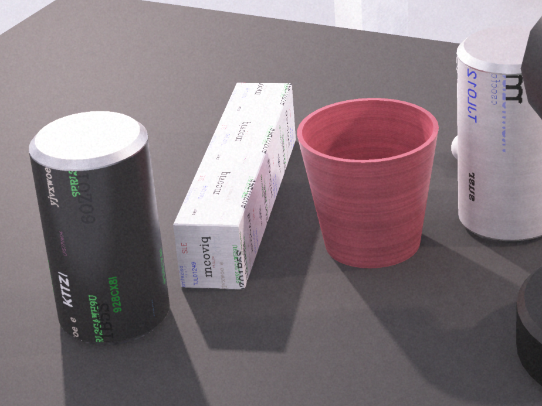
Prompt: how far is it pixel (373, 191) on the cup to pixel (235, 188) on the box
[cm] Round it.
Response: 9cm

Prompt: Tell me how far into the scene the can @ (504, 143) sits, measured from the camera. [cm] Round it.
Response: 88cm

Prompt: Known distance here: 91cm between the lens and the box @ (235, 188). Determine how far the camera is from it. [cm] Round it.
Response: 91cm

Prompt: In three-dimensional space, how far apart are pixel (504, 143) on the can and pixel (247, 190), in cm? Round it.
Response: 16cm

